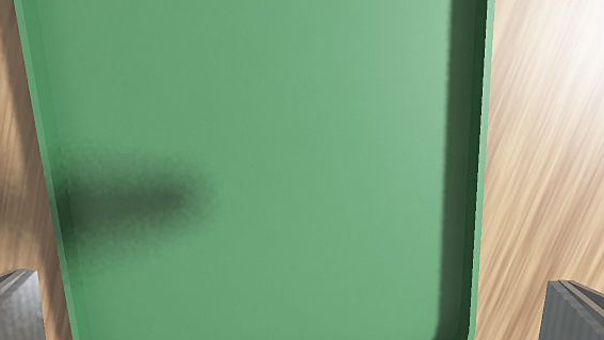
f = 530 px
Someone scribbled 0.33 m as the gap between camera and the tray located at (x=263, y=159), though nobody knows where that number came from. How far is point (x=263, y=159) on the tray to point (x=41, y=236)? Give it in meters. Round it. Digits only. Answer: 0.1
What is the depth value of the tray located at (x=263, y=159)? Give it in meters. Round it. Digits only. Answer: 0.21
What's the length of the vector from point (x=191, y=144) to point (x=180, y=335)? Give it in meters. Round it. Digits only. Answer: 0.08
